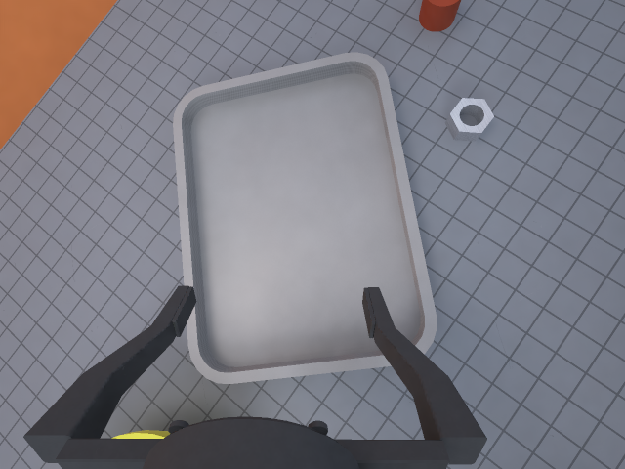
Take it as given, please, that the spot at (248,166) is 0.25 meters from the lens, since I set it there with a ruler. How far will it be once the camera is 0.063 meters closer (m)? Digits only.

0.187

